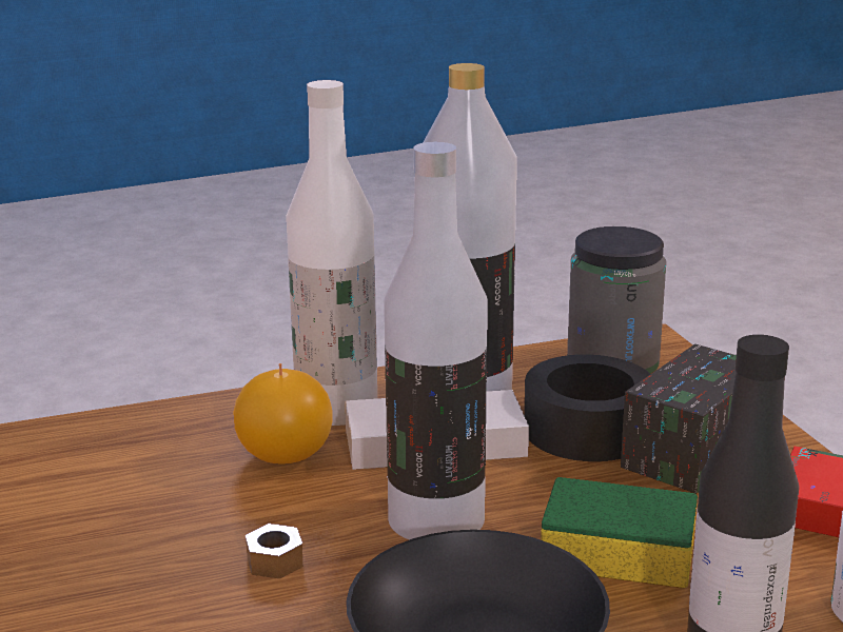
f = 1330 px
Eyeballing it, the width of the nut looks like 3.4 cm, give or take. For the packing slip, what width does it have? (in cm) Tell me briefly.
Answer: 4 cm, roughly.
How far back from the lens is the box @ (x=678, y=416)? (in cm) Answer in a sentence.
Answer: I'd estimate 106.8 cm.
